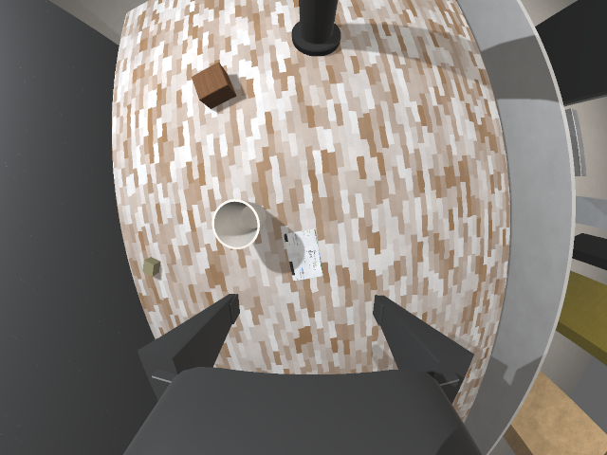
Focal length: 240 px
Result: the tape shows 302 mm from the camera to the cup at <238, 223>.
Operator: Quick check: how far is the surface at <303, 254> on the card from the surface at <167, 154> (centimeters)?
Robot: 25.1 cm
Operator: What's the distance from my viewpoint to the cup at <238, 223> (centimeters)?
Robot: 30.2 cm
